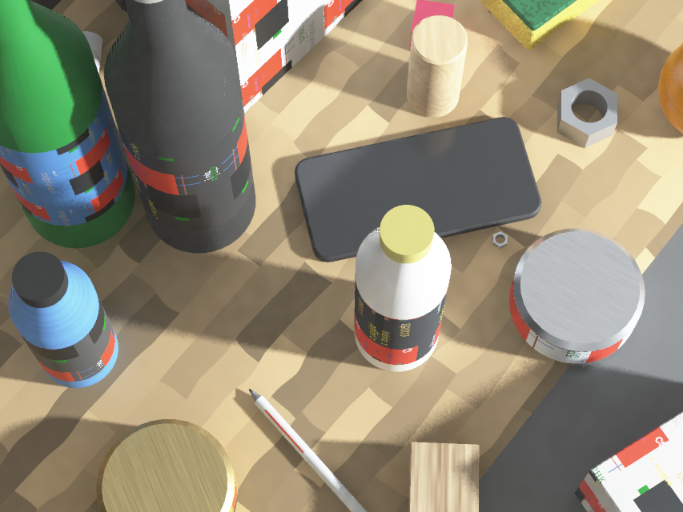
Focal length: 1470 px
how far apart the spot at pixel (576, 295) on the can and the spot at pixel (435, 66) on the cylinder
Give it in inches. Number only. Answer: 6.9
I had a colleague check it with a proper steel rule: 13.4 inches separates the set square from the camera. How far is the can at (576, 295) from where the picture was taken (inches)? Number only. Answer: 37.3
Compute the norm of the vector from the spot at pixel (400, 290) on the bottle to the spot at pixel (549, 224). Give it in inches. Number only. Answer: 7.9
